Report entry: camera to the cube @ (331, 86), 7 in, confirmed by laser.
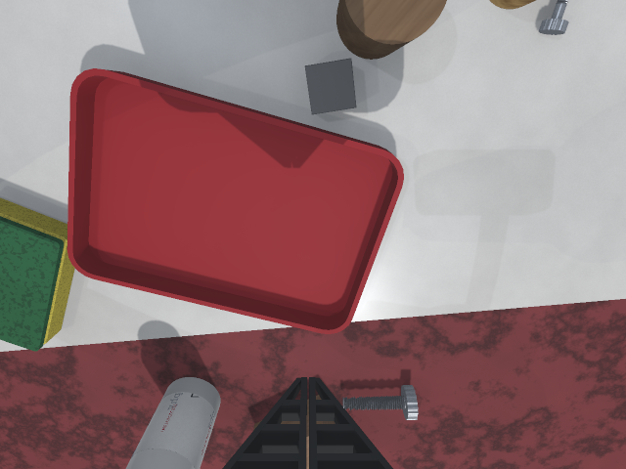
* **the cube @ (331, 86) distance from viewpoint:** 7 in
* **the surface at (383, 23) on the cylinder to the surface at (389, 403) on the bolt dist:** 10 in
